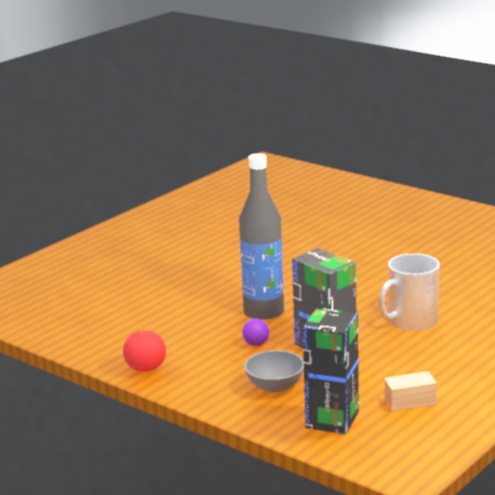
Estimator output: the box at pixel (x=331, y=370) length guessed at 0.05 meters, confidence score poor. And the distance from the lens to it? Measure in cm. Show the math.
Physical size ≈ 19.0 cm
Edge pixels: (330, 309), (331, 431)
Size in pixels = √((331 - 330)² + (431 - 309)²) = 122 px
Focal length ≈ 1260 px
Distance from the camera = focal length × physical size / size in pixels = 1260 × 19.0 / 122 = 196.2 cm
